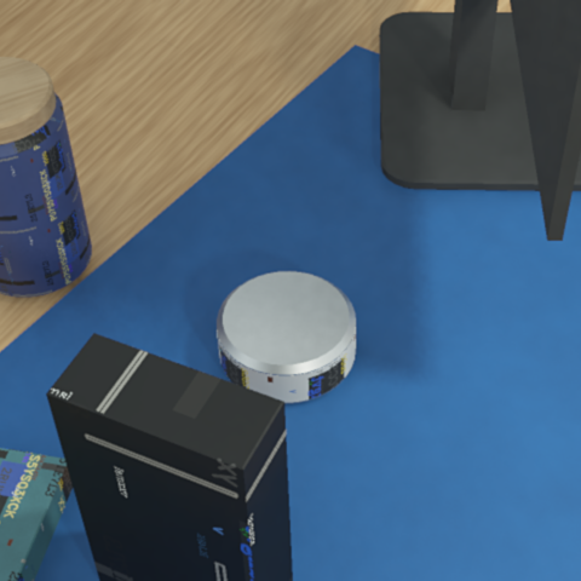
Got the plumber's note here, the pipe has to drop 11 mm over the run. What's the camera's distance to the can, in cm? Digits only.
68.2
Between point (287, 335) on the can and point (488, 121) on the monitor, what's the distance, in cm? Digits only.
27.9
